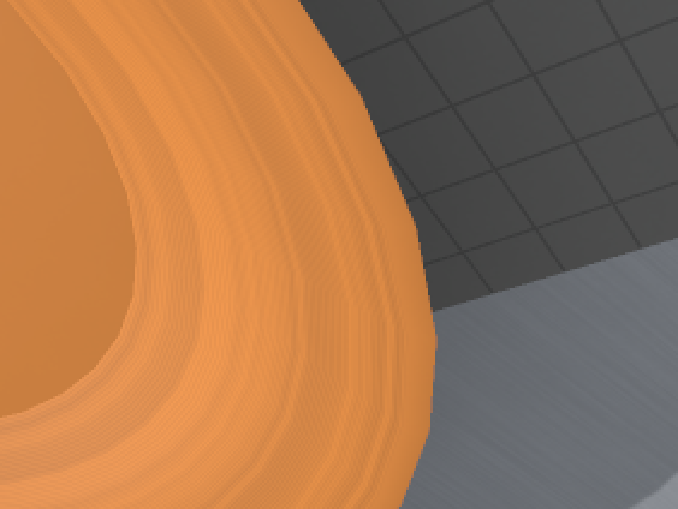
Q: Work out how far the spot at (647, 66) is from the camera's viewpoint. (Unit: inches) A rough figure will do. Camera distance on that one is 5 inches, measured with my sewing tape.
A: 5
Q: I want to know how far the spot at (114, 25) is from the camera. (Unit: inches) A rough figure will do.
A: 5
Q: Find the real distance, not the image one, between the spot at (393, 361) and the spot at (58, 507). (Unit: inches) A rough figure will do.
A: 3
